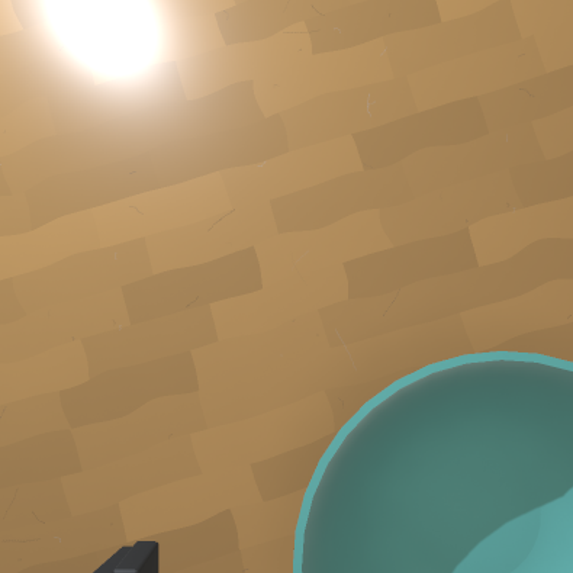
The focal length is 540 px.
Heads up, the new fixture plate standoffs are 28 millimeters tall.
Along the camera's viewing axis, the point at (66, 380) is 243 millimeters out.
